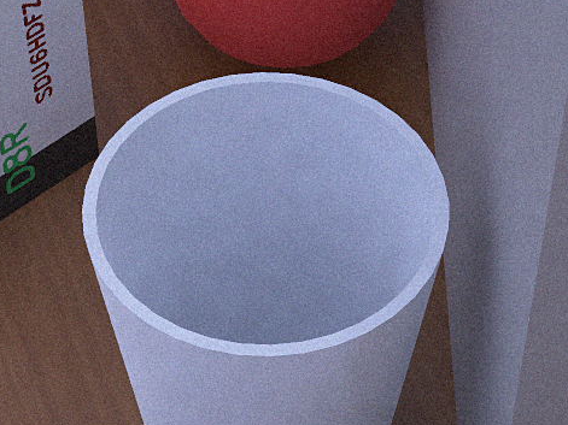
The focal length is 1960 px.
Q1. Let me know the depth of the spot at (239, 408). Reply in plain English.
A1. Measured from the camera, the spot at (239, 408) is 43.4 cm away.

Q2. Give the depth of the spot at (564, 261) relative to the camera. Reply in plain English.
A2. The range from the camera to the spot at (564, 261) is 36.7 cm.

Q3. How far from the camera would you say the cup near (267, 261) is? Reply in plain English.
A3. The z-distance from the camera to the cup near (267, 261) is 50.4 cm.

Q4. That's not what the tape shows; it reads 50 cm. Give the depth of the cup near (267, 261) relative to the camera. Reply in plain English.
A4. The camera is separated from the cup near (267, 261) by 50 cm.

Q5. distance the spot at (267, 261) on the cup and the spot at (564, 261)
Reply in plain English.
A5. Measured point to point, the spot at (267, 261) on the cup and the spot at (564, 261) are 14.7 cm apart.

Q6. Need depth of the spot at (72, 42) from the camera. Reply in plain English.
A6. Relative to the camera, the spot at (72, 42) sits at a depth of 54 cm.

